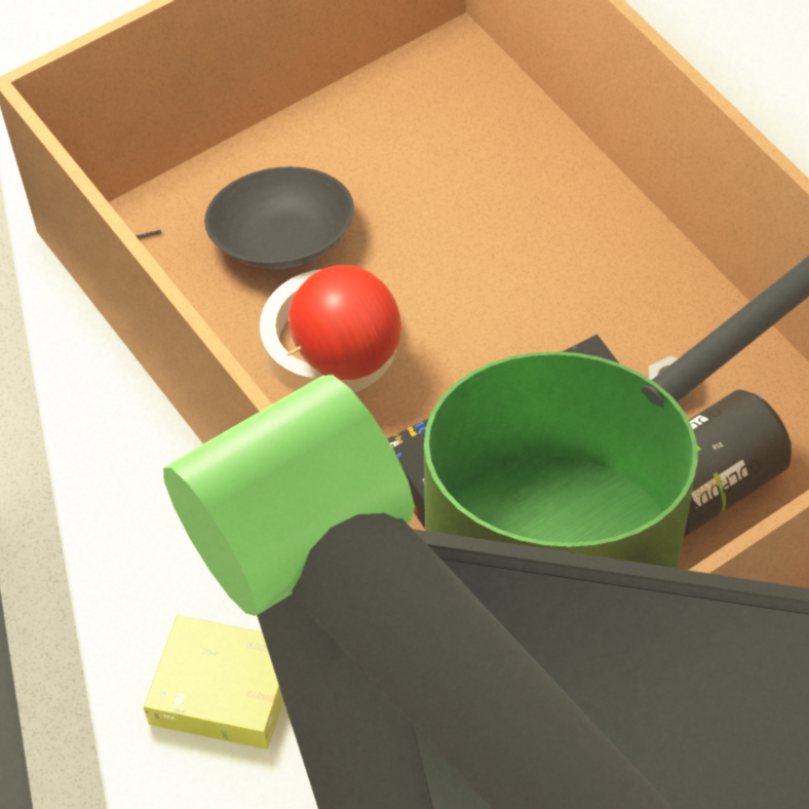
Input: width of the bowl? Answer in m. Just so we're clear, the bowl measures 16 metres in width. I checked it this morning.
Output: Roughly 0.11 metres. The 16 metres figure must have the wrong number or unit.
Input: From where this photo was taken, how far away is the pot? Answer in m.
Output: approximately 1.5 metres
